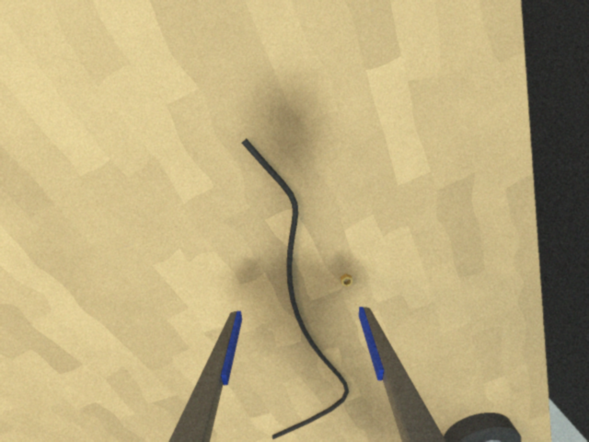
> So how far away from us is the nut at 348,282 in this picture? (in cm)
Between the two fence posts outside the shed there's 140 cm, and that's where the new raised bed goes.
Roughly 24.5 centimetres.
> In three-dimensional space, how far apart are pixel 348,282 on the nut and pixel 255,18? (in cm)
Roughly 20.6 centimetres.
